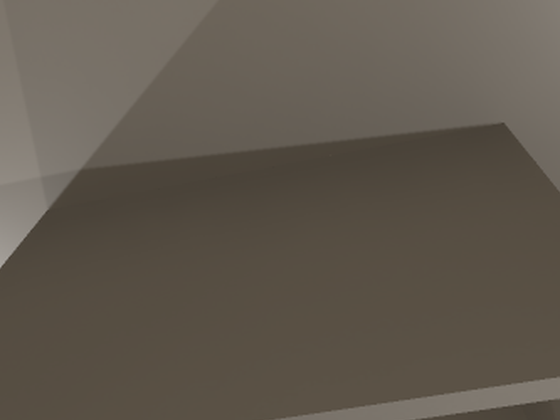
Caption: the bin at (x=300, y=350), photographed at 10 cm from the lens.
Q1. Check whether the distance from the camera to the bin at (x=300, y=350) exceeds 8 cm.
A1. yes

